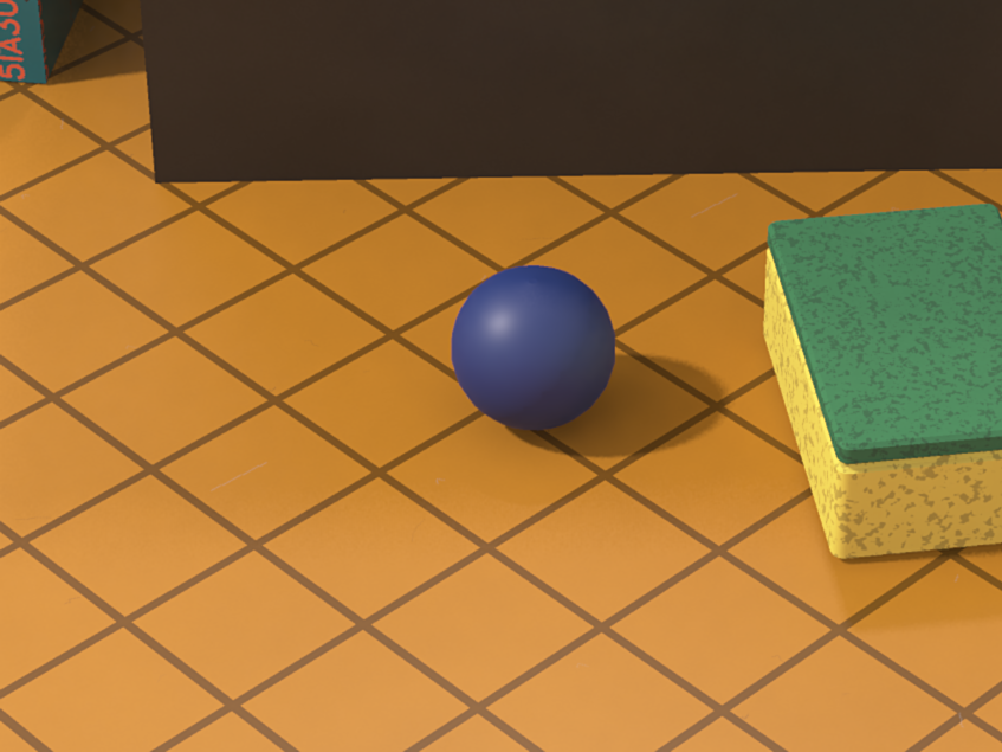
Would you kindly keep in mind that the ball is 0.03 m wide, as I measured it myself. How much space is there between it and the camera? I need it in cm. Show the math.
Physical size ≈ 3.0 cm (given)
Opposite edges: (451, 347), (614, 347)
Apparent size = 614 - 451 = 163 px
Focal length ≈ 3610 px
Distance = focal length × physical size / apparent size = 3610 × 3.0 / 163 = 66.4 cm
